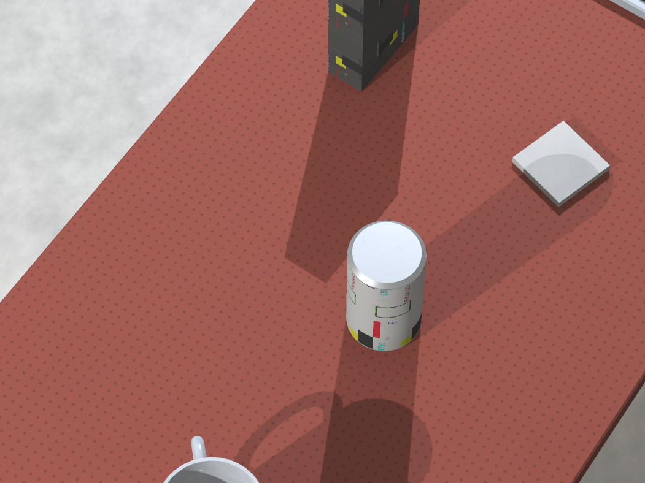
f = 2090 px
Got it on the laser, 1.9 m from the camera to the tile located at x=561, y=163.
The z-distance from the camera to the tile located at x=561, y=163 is 1.9 m.
